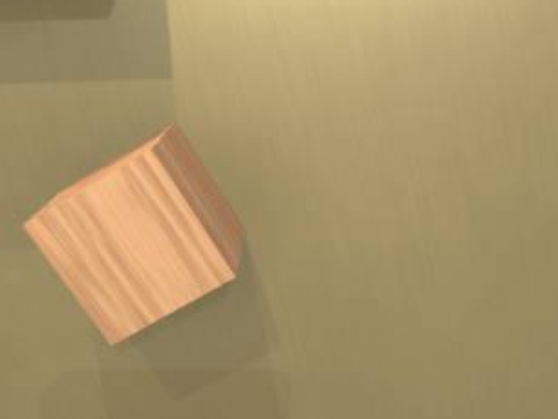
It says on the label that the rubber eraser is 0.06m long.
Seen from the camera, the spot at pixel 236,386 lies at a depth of 0.274m.
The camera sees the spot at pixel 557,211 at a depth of 0.252m.
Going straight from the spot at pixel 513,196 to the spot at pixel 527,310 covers 0.047m.
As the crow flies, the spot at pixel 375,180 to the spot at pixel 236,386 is 0.1m.
